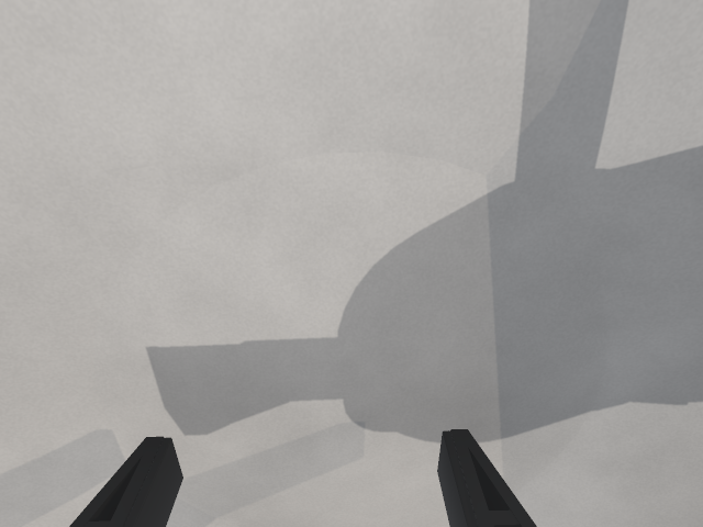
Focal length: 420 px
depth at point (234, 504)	5.5 inches
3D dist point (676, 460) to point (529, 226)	3.7 inches
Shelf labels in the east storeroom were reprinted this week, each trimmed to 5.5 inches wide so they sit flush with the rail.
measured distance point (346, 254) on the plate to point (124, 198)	1.9 inches
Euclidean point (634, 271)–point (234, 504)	5.5 inches
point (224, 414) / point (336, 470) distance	1.6 inches
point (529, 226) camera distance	3.8 inches
